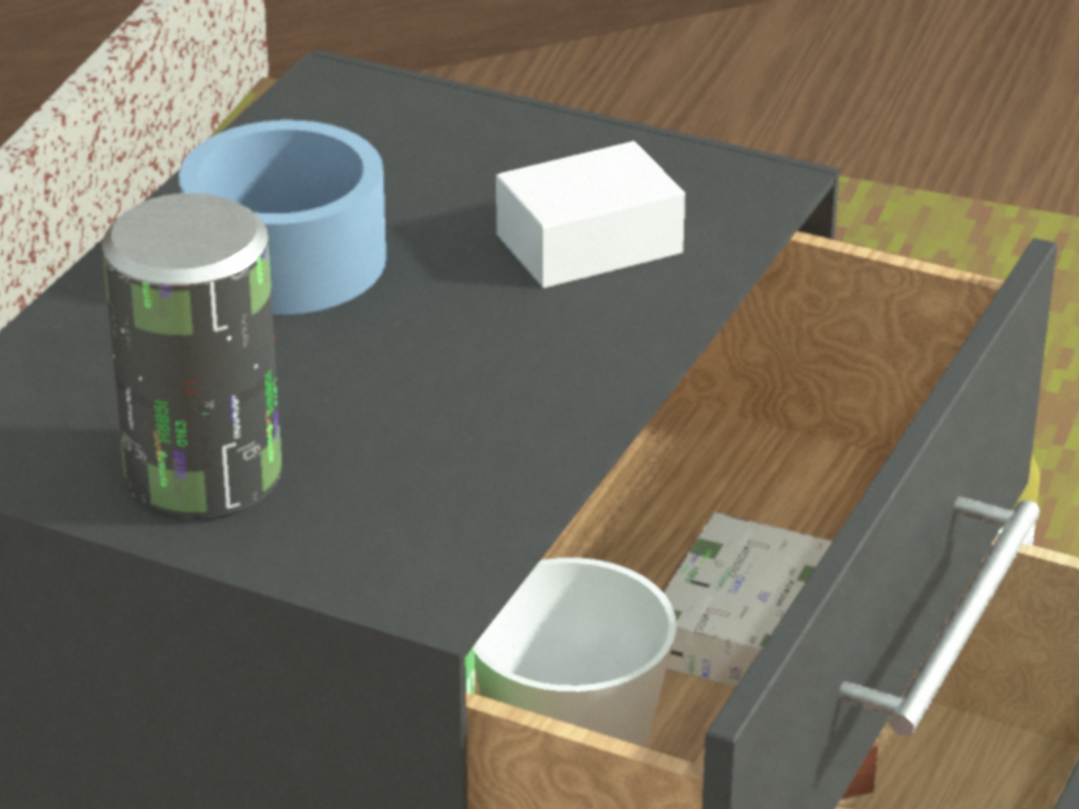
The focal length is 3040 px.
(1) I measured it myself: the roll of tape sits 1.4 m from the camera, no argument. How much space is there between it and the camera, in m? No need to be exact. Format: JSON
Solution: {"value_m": 1.4}
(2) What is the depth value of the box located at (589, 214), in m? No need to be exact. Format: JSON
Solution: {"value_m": 1.3}
